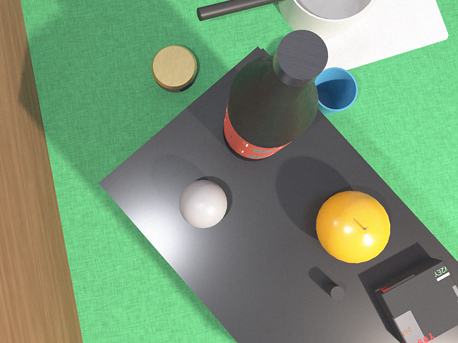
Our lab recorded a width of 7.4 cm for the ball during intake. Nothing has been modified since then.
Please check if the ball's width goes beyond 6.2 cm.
Yep.
